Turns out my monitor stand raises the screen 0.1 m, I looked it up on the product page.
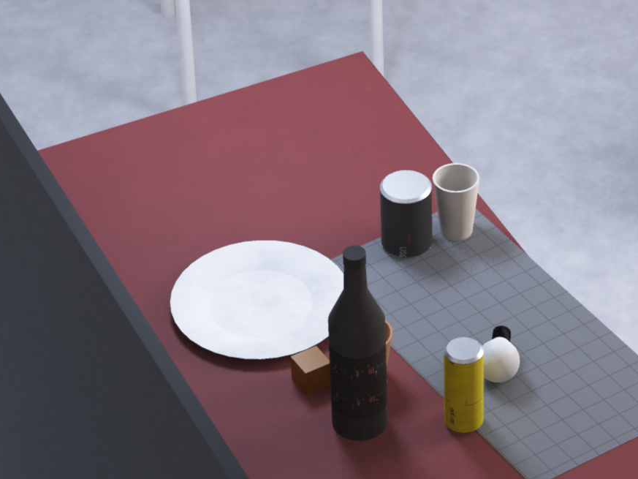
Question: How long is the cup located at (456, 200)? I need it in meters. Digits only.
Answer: 0.11

